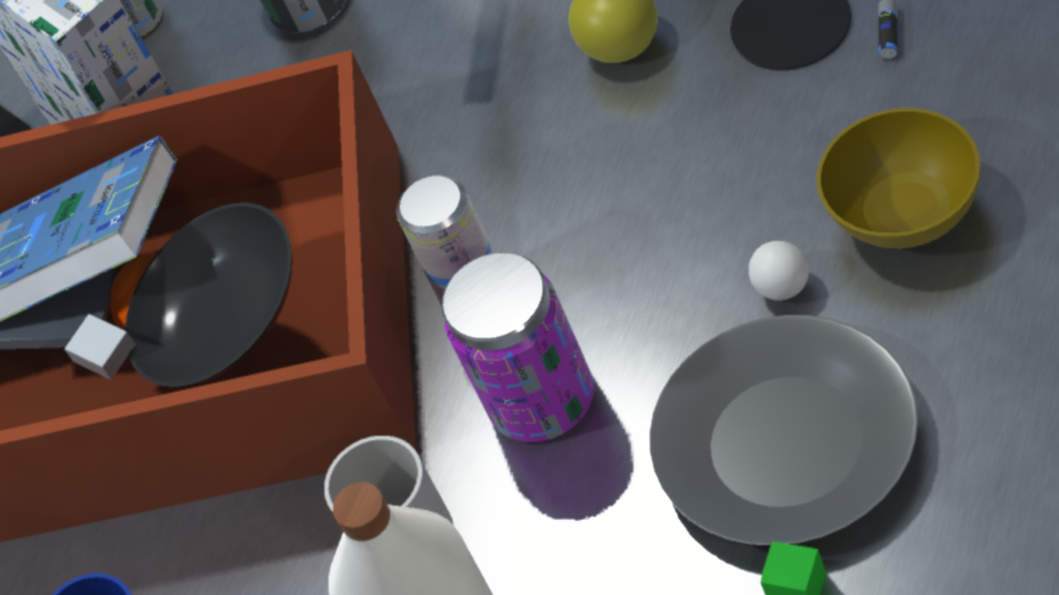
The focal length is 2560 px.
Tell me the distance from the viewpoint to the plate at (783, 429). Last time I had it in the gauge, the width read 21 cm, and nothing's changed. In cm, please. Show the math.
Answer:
Real size ≈ 21.0 cm (as stated)
Endpoints: (650, 429), (916, 429)
Size in pixels = 916 − 650 = 266 px
Depth = focal length × real size / size in pixels = 2560 × 21.0 / 266 = 202.1 cm
